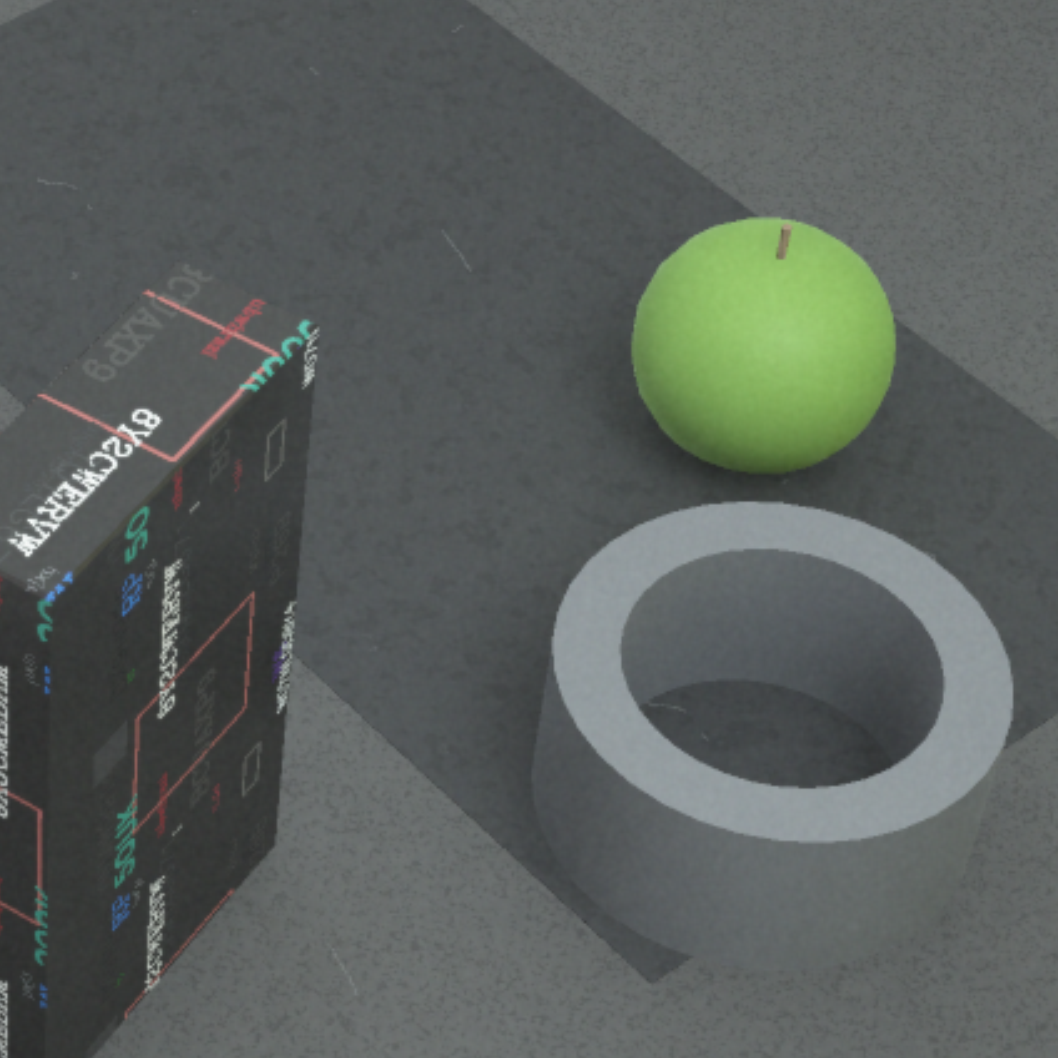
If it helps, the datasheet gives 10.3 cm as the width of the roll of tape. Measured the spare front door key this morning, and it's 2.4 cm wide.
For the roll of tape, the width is 10.3 cm.
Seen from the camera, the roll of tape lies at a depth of 91.3 cm.
